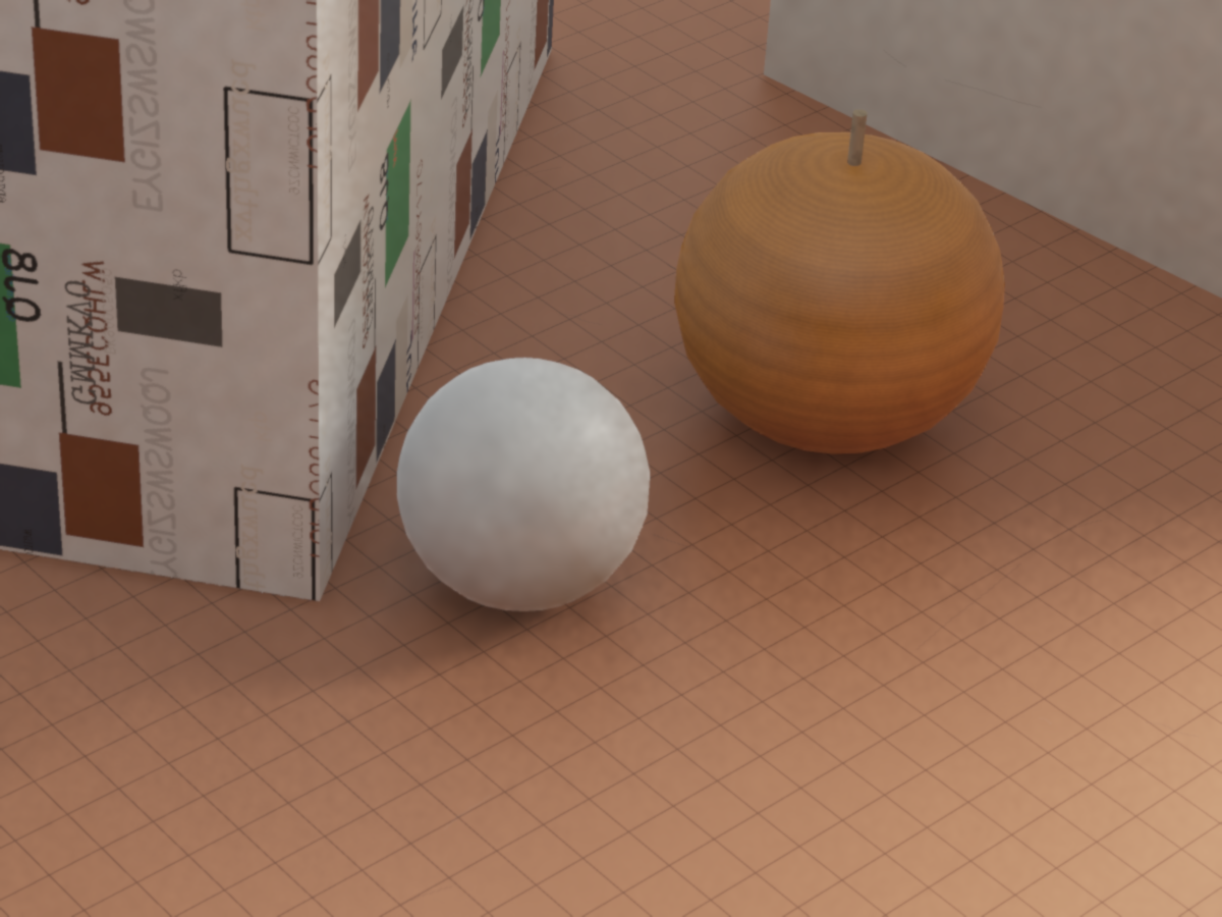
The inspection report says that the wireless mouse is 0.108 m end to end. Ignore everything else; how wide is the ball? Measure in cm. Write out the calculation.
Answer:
Depth ≈ 51.1 cm
Edge pixels: (397, 484), (648, 484)
Apparent span = 648 - 397 = 251 px
Focal length ≈ 3060 px
True span = depth × apparent span / focal length = 51.1 × 251 / 3060 = 4.2 cm
